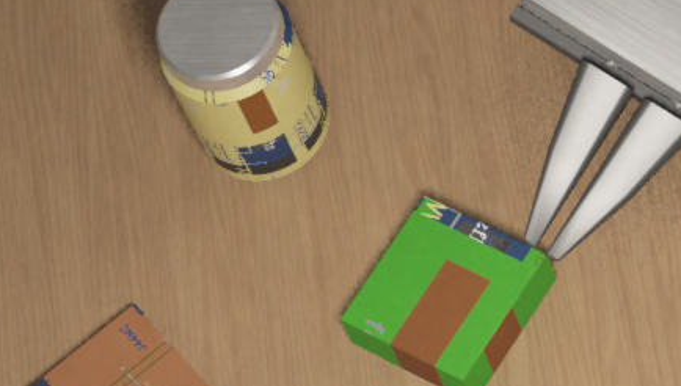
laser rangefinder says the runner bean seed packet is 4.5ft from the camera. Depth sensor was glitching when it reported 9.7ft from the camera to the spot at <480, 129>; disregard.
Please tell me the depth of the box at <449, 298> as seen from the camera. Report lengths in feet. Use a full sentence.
Seen from the camera, the box at <449, 298> lies at a depth of 6.8ft.

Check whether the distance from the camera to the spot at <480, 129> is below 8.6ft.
Yes.

